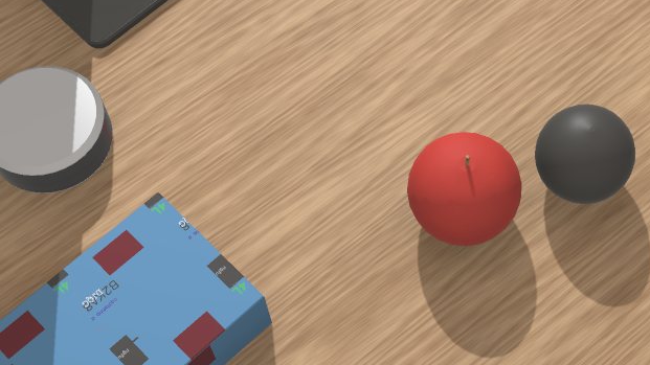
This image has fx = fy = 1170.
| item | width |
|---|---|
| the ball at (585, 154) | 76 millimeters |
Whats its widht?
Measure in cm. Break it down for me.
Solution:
Real span: about 7.6 cm (your figure)
Answer: 7.6 cm
